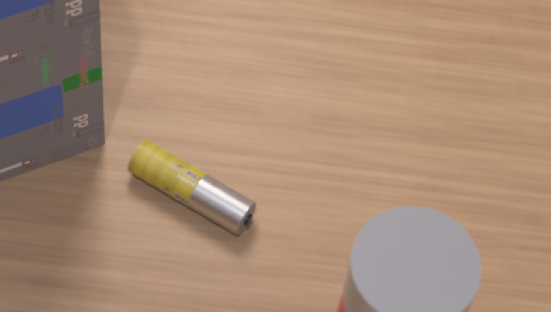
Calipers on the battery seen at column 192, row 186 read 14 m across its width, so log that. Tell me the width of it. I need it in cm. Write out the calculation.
14 m can't be right, so I'll go by the picture.
Distance from the camera ≈ 63.6 cm
Endpoints: (182, 203), (201, 171)
Apparent size = √((201 − 182)² + (203 − 171)²) = 37 px
Focal length ≈ 1680 px
True size = distance from the camera × apparent size / focal length = 63.6 × 37 / 1680 = 1.4 cm
